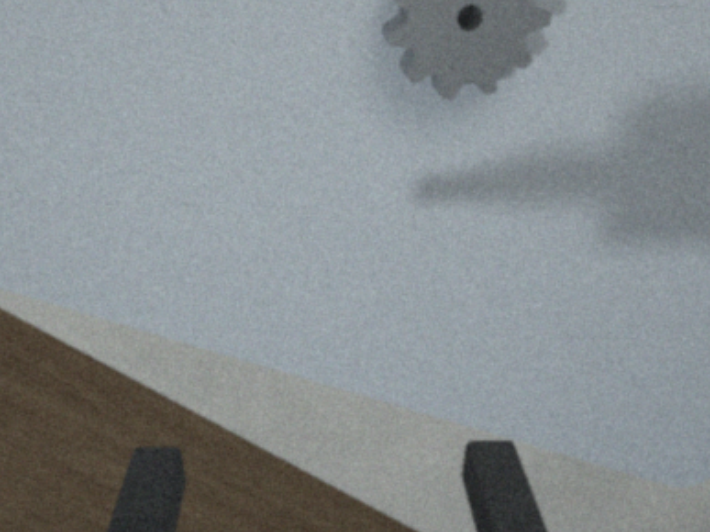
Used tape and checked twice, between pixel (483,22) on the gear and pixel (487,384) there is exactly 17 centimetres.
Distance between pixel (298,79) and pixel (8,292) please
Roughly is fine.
It comes to 15 centimetres.

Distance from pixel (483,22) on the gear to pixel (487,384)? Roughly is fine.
17 centimetres, going by the figure you gave.

